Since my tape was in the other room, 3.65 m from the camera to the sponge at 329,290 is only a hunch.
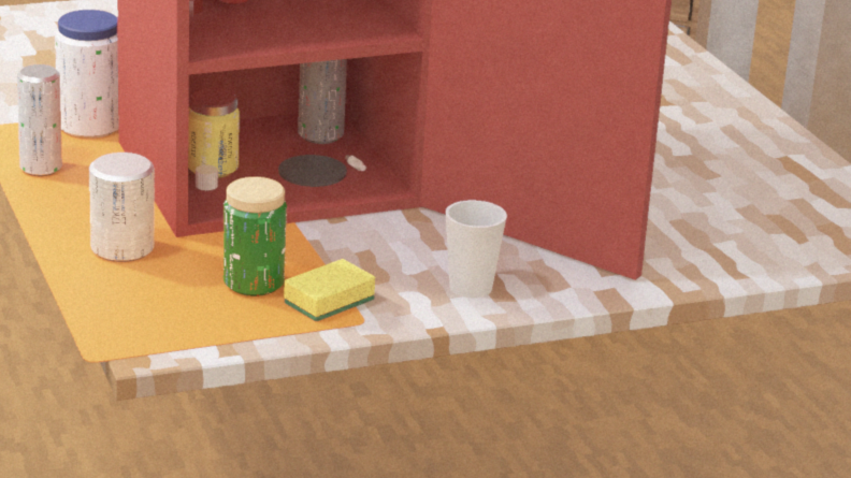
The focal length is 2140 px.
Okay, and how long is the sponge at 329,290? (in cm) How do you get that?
Distance ≈ 240.4 cm
Edges: (288, 305), (370, 275)
Apparent size = √((370 − 288)² + (305 − 275)²) = 87 px
Actual size = distance × apparent size ÷ focal length = 240.4 × 87 ÷ 2140 = 9.8 cm
